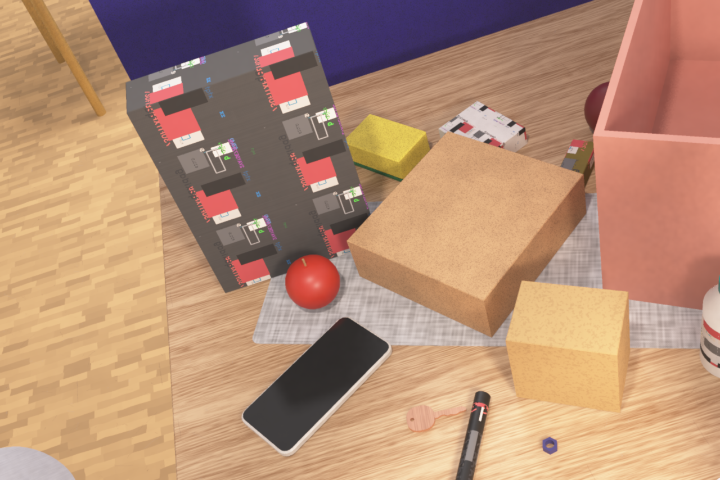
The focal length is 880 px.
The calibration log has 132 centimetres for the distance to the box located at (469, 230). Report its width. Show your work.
Distance = 132.0 cm (your figure)
Edge pixels: (406, 176), (537, 275)
Apparent span = √((537 − 406)² + (275 − 176)²) = 164 px
True span = distance × apparent span ÷ focal length = 132.0 × 164 ÷ 880 = 24.6 cm
